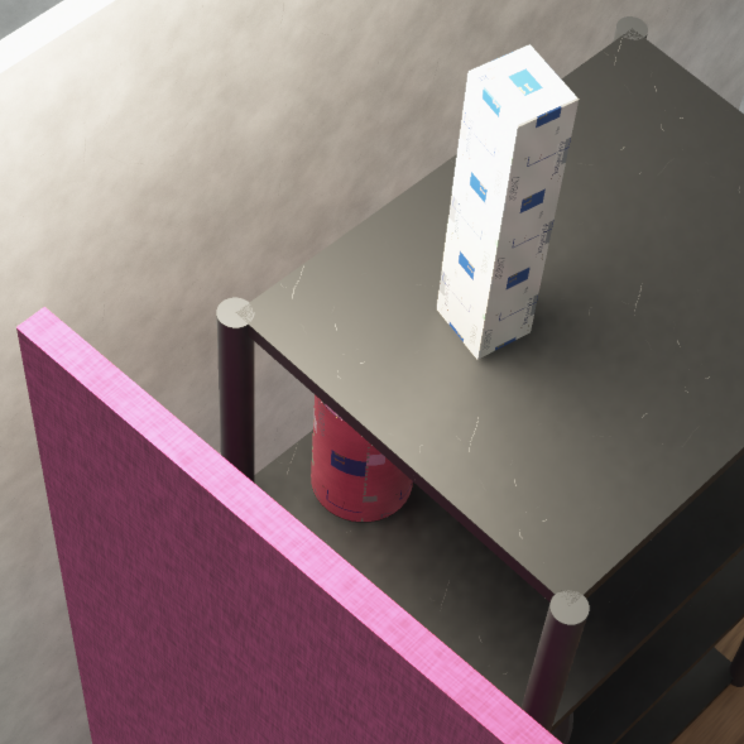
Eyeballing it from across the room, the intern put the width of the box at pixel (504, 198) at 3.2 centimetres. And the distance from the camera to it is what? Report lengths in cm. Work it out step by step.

Real size ≈ 5.5 cm
Opposite edges: (453, 195), (555, 209)
Size in the image = √((555 - 453)² + (209 - 195)²) = 103 px
Focal length ≈ 1900 px
Distance = focal length × real size / size in the image = 1900 × 5.5 / 103 = 101.5 cm
